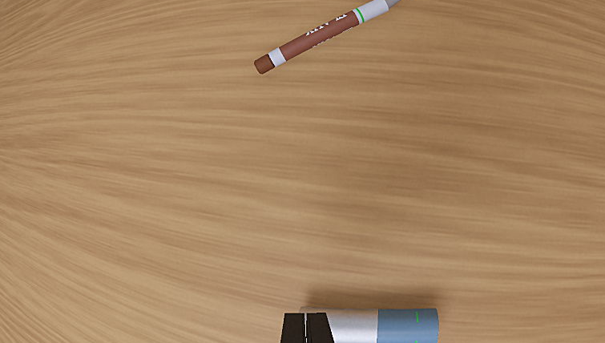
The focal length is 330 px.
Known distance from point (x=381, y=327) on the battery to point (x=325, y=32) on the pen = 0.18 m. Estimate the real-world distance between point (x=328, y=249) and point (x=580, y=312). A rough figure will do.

0.18 m

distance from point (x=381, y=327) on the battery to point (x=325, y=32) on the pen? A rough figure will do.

0.18 m

